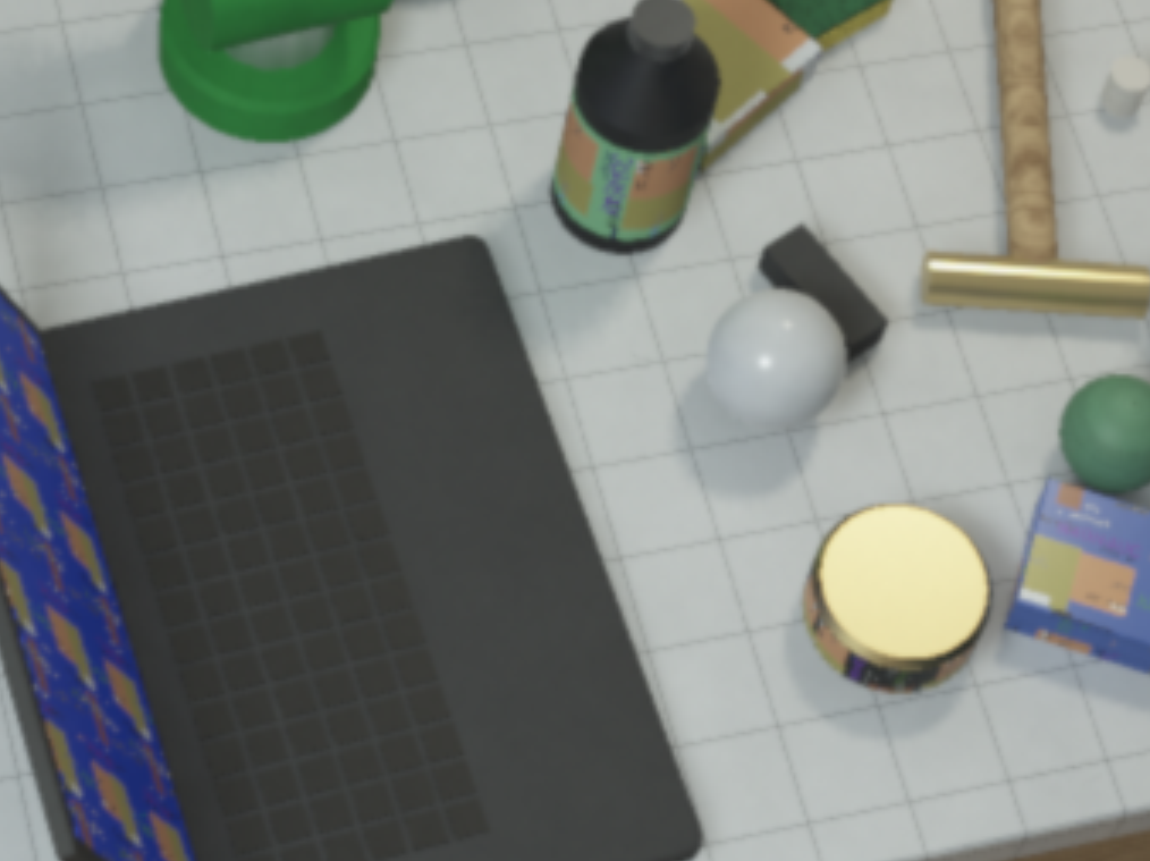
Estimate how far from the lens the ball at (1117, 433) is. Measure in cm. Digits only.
190
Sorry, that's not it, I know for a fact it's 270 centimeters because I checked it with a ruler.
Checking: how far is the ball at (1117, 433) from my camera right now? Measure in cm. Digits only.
270
